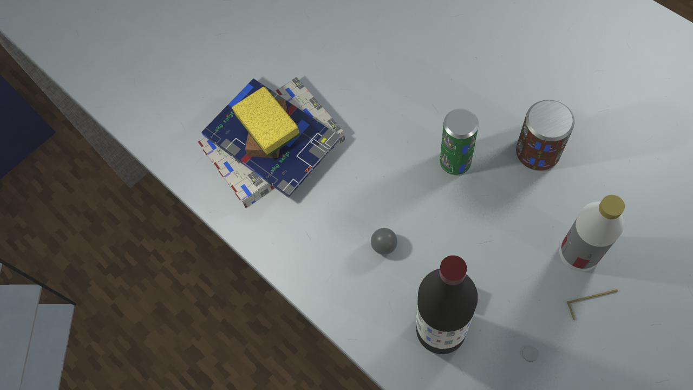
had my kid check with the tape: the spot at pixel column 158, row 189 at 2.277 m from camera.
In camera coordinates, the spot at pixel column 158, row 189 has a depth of 2.277 m.
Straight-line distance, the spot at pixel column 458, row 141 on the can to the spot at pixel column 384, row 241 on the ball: 0.203 m.
